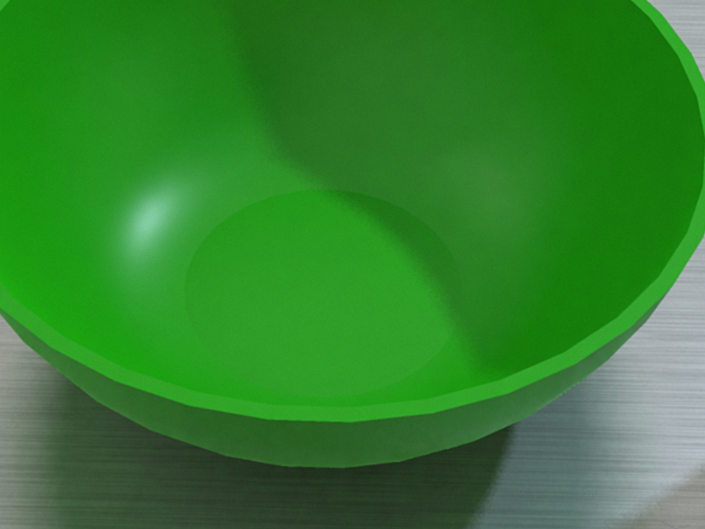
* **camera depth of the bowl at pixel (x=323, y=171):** 36 centimeters
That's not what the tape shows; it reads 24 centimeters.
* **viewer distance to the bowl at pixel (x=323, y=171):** 24 centimeters
